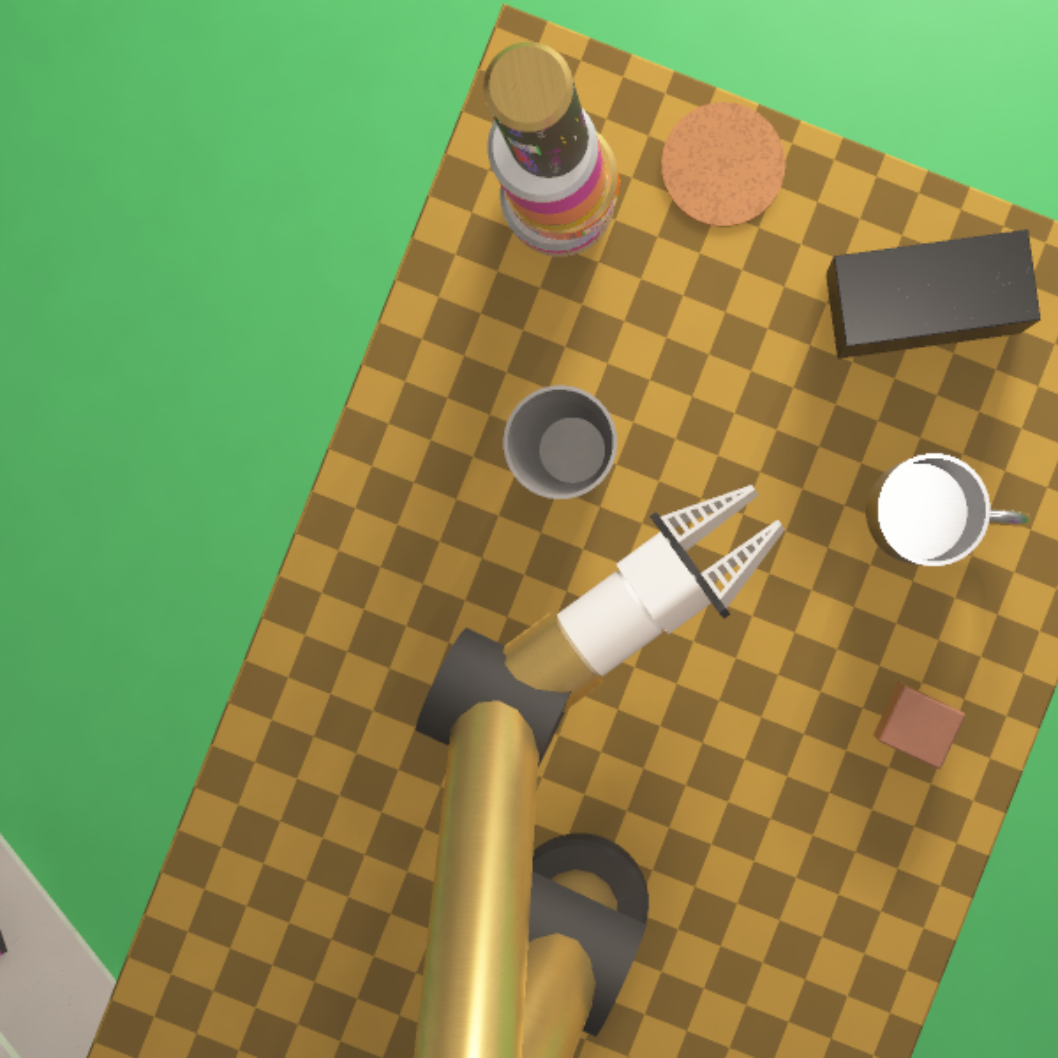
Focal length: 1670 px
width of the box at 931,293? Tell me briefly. Looks like 7.3 centimetres.
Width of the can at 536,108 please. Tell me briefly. I'd estimate 5 centimetres.
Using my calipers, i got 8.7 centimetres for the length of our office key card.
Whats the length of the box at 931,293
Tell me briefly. Estimated 14.8 centimetres.
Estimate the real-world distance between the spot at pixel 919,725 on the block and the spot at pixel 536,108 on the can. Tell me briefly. Just about 54 centimetres.
